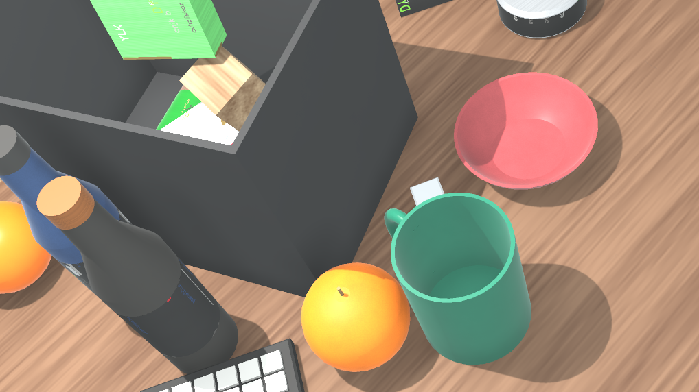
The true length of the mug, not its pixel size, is 0.14 metres.
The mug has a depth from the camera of 0.74 metres.
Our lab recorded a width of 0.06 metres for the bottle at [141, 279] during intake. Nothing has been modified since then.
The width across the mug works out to 0.09 metres.
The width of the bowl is 0.12 metres.
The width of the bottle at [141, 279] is 0.06 metres.
